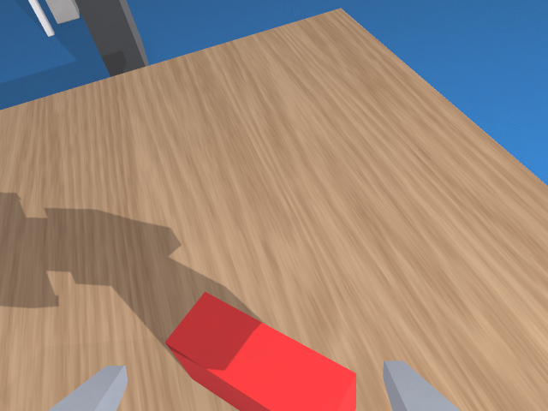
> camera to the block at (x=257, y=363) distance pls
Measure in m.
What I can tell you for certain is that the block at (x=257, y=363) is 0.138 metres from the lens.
The depth of the block at (x=257, y=363) is 0.138 metres.
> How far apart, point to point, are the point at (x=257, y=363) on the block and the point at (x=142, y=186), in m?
Between the point at (x=257, y=363) on the block and the point at (x=142, y=186), the distance is 0.148 metres.
